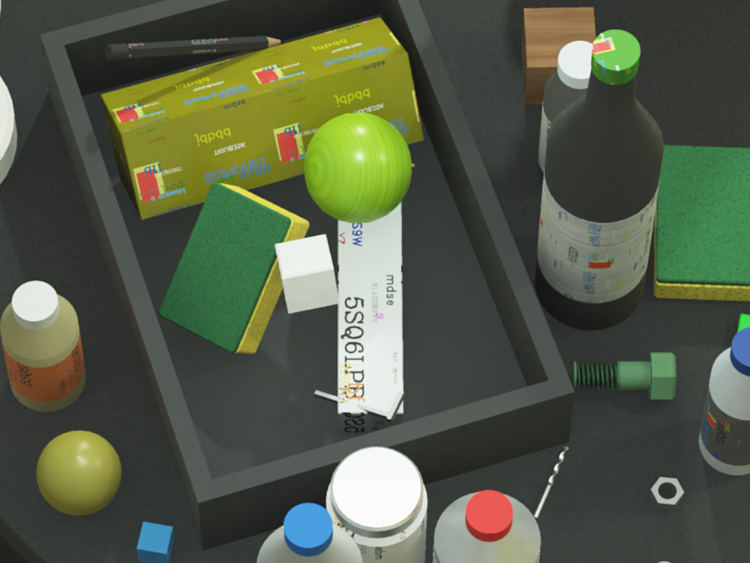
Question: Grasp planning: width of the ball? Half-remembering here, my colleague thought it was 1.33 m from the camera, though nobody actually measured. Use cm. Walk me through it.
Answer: Depth ≈ 237.8 cm
Opposite edges: (36, 473), (121, 473)
Apparent size = 121 - 36 = 85 px
Focal length ≈ 3590 px
Physical size = depth * apparent size / focal length = 237.8 * 85 / 3590 = 5.6 cm
